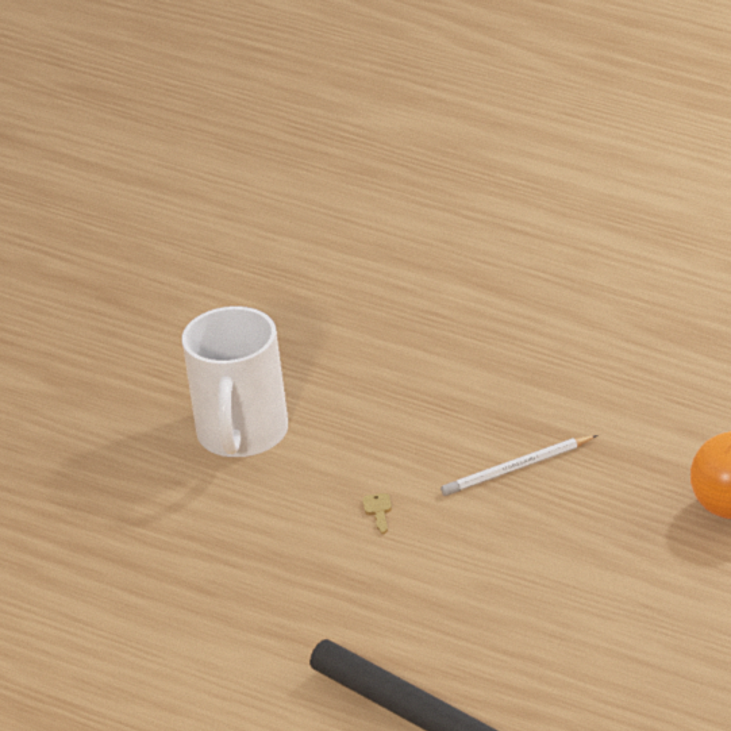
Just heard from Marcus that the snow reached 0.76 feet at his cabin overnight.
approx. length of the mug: 0.4 feet
